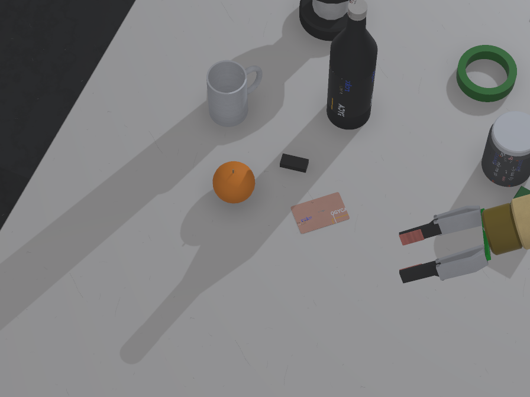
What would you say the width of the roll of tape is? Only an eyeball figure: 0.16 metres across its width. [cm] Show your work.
Depth ≈ 244.2 cm
Opposite edges: (458, 66), (515, 80)
Span in the image = √((515 - 458)² + (80 - 66)²) = 59 px
Focal length ≈ 1410 px
True span = depth × span in the image / focal length = 244.2 × 59 / 1410 = 10.2 cm
